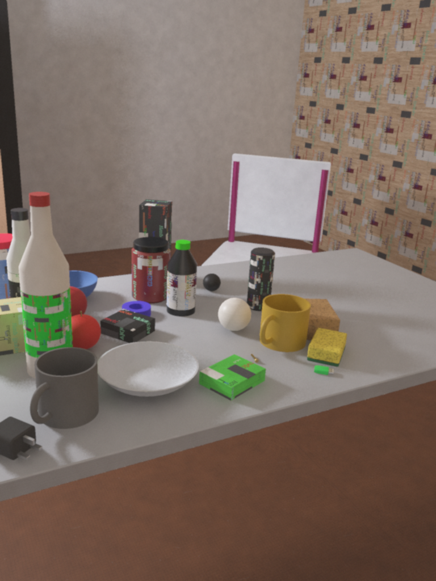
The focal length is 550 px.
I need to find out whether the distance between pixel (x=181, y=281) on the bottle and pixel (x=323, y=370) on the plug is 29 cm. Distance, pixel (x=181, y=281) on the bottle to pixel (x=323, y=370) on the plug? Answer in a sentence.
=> I get 35.1 cm.
